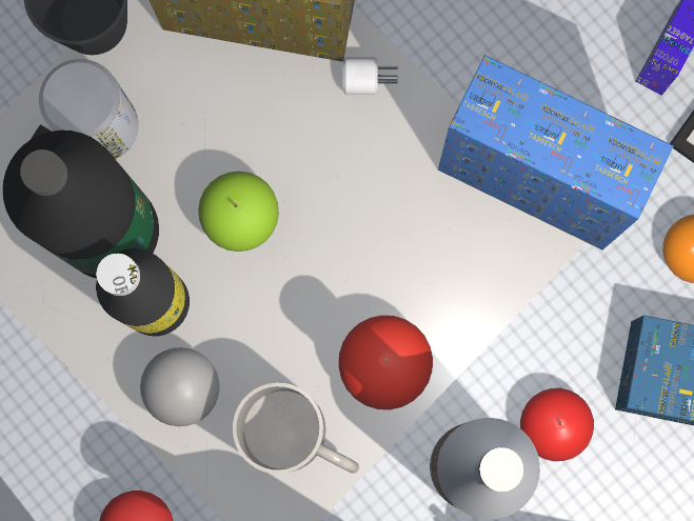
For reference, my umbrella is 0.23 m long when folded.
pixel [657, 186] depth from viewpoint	1.49 m.
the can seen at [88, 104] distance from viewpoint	1.38 m.
